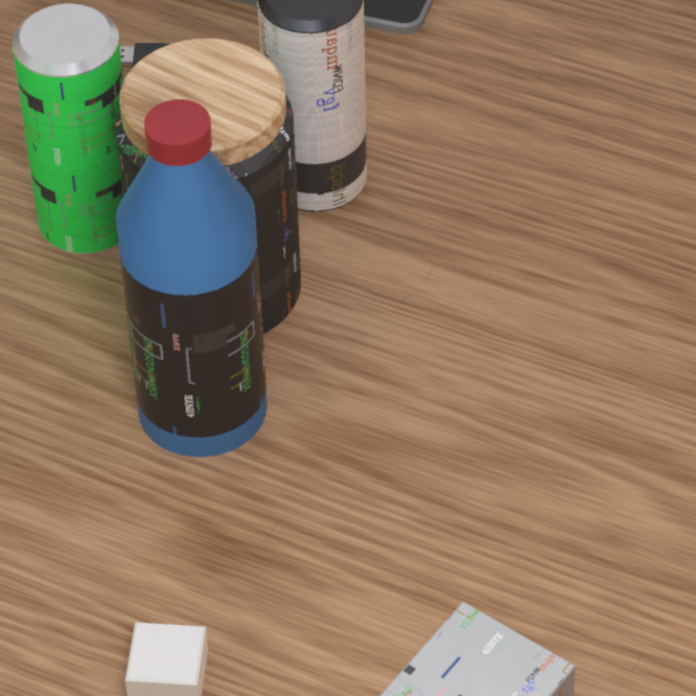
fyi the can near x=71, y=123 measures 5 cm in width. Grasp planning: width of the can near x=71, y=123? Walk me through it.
True size = 5.0 cm (your figure)
So the width is 5.0 cm.
